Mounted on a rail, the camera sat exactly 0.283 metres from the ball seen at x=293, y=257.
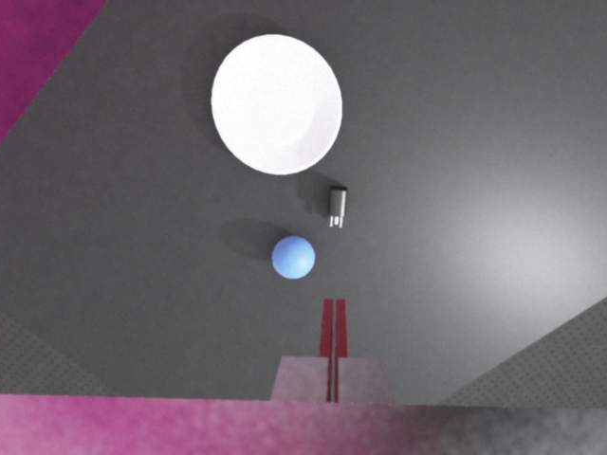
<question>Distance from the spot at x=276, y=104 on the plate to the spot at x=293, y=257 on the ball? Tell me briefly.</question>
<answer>0.139 metres</answer>
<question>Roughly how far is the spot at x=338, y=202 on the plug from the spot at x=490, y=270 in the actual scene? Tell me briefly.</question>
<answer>0.186 metres</answer>
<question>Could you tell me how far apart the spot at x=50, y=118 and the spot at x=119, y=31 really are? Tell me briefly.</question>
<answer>0.106 metres</answer>
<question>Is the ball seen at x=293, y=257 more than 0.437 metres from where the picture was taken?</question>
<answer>no</answer>
